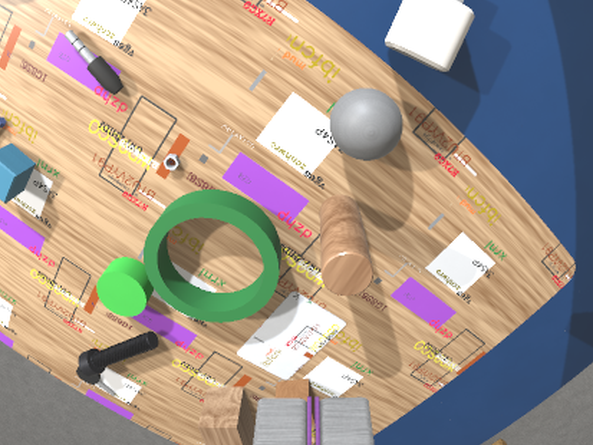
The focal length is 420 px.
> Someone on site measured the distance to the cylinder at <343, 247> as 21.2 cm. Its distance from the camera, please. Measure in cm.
21.2 centimetres
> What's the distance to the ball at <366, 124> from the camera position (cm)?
about 21.5 centimetres
